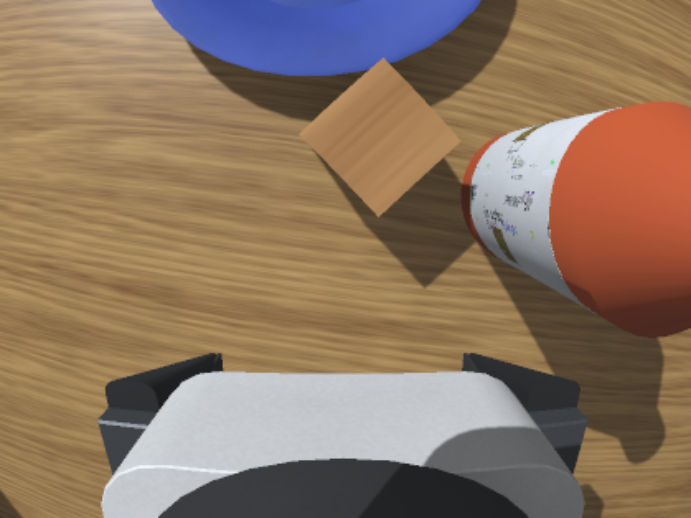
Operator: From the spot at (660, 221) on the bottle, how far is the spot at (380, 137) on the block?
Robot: Around 10 cm, point to point.
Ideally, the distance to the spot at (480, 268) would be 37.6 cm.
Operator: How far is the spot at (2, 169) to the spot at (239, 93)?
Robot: The distance is about 14.2 cm.
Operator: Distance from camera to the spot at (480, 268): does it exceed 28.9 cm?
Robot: No
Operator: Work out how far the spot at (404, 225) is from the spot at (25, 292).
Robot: roughly 20.7 cm
